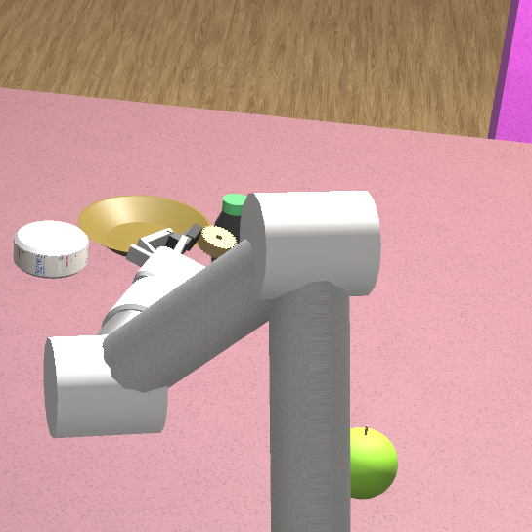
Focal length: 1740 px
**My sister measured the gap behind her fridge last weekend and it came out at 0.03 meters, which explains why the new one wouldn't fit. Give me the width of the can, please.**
0.08 meters

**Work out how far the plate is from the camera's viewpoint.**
2.1 meters

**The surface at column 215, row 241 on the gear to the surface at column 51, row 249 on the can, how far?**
0.42 meters

